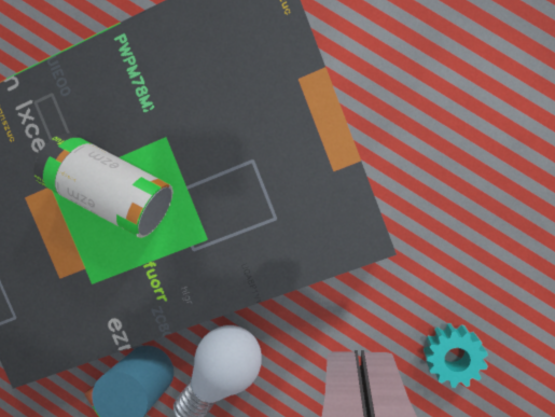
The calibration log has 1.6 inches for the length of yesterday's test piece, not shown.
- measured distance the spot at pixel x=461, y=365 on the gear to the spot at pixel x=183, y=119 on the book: 6.9 inches
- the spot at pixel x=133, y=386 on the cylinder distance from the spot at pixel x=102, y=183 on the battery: 3.9 inches
